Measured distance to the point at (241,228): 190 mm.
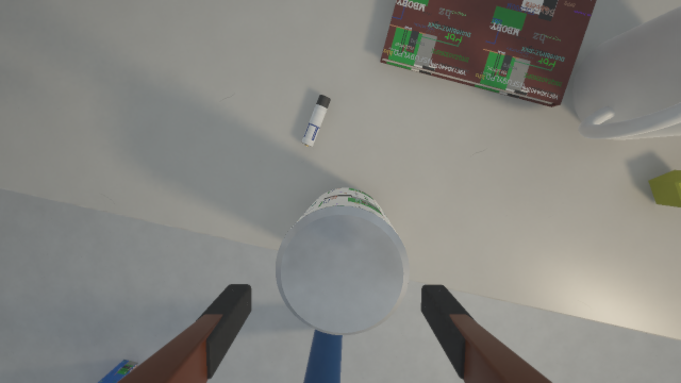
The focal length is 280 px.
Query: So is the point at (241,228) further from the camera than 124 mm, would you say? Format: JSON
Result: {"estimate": true}
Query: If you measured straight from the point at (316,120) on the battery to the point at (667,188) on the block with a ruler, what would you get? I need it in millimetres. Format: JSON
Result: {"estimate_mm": 215}
